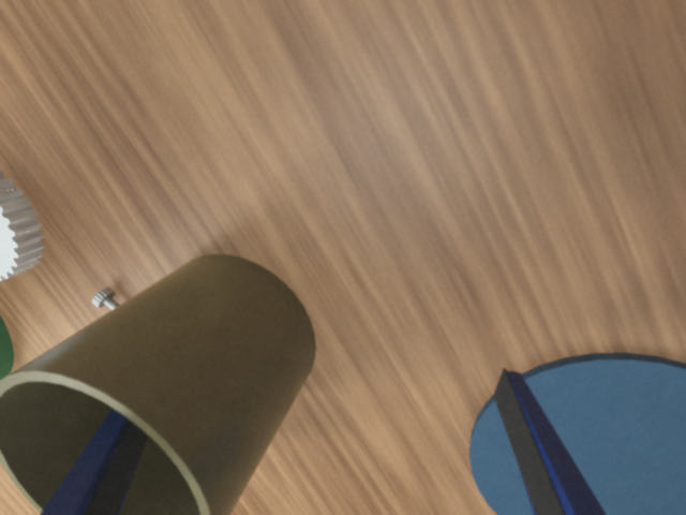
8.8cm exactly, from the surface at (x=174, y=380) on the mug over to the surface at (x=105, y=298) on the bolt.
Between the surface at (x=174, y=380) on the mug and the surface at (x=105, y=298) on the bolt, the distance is 8.8cm.
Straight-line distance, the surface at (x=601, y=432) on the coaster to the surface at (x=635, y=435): 0.8cm.
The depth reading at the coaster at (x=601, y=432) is 12.2cm.
